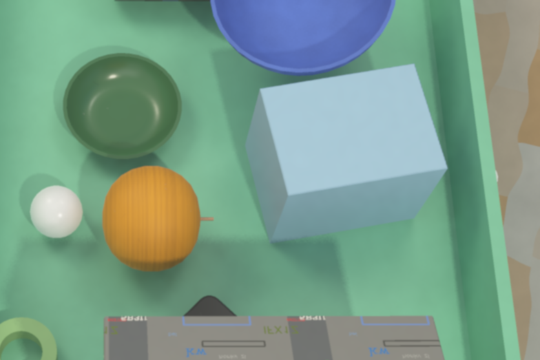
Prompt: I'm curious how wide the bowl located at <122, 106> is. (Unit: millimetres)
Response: 94 mm

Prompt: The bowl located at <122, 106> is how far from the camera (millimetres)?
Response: 922 mm

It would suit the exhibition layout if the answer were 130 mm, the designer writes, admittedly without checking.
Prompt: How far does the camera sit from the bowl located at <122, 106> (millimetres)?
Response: 922 mm

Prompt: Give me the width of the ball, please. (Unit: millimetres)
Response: 39 mm

